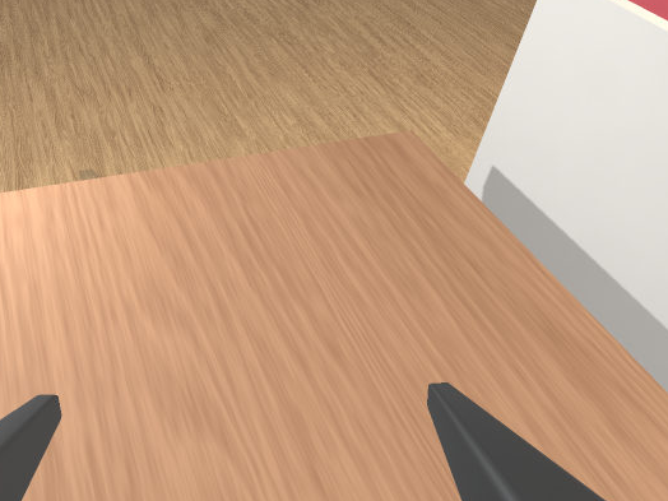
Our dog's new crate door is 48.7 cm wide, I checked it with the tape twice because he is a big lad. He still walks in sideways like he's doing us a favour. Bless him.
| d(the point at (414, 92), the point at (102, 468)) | 197 cm |
